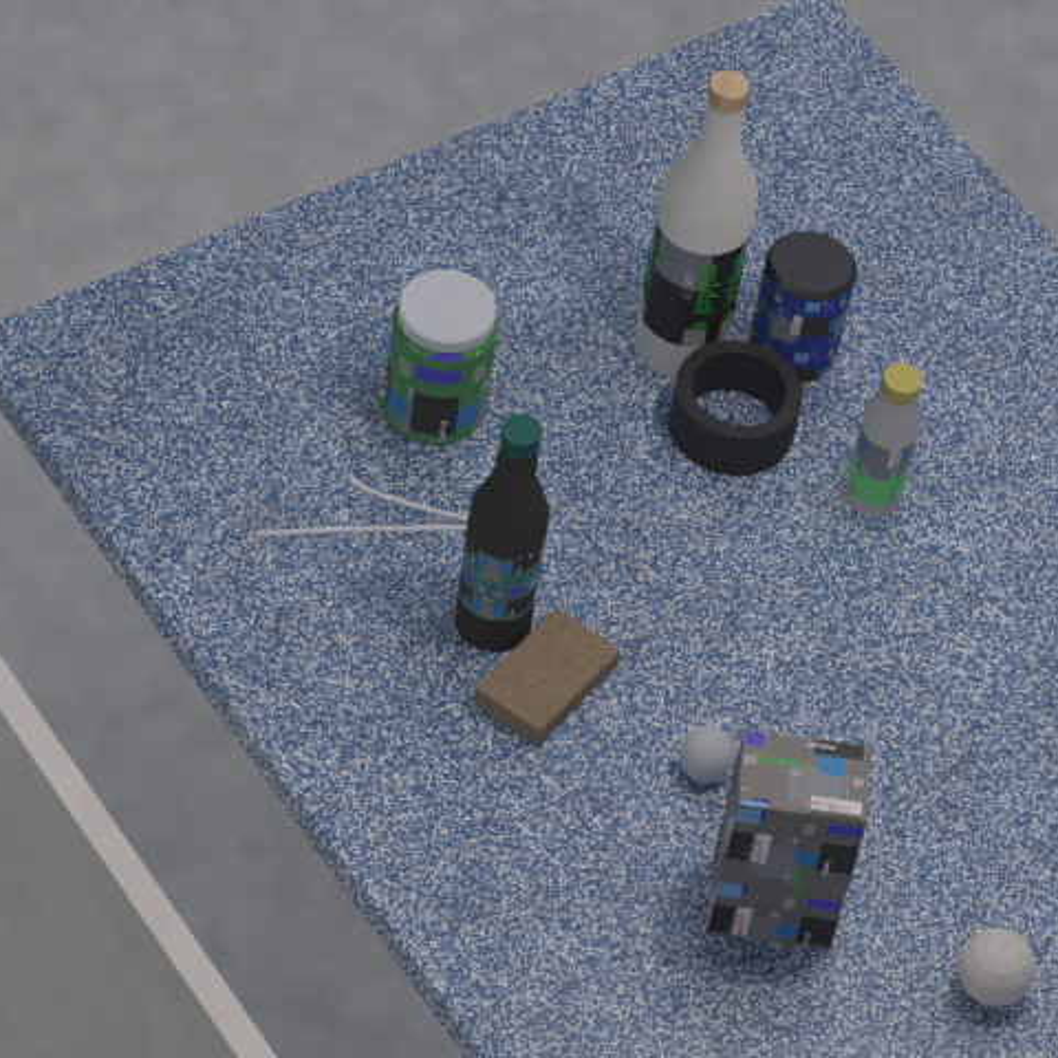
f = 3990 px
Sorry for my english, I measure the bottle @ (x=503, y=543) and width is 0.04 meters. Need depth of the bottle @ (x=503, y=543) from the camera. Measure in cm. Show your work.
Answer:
True size = 4.0 cm (as stated)
Endpoints: (468, 527), (544, 538)
Apparent size = √((544 − 468)² + (538 − 527)²) = 77 px
Distance = focal length × true size / apparent size = 3990 × 4.0 / 77 = 207.3 cm
